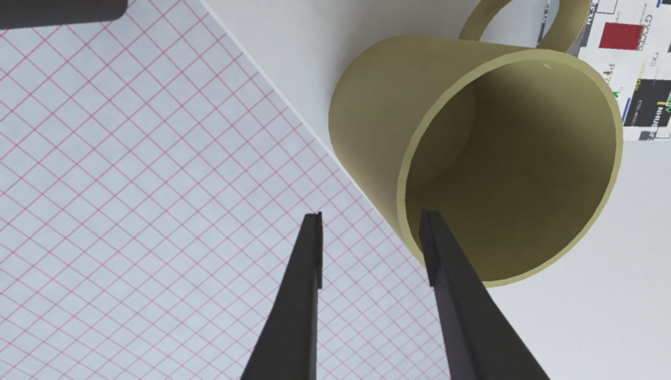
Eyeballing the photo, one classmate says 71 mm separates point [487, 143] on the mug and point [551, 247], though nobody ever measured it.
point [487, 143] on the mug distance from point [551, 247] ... 80 mm
